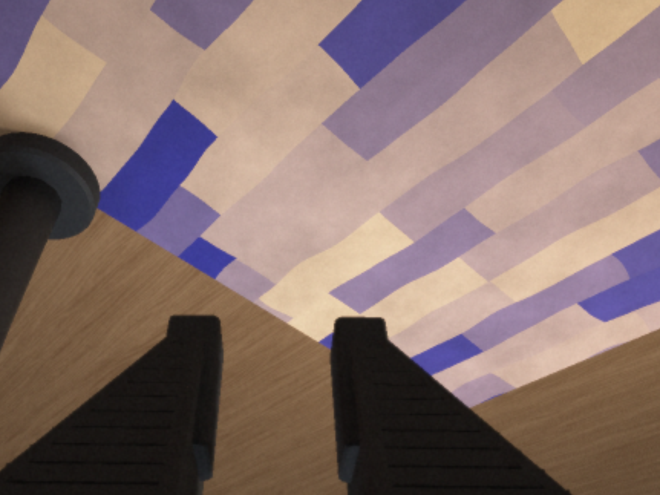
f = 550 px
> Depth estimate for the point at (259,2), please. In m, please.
0.335
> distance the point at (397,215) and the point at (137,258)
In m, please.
1.104
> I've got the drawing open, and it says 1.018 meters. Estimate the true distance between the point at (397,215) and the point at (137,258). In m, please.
1.018
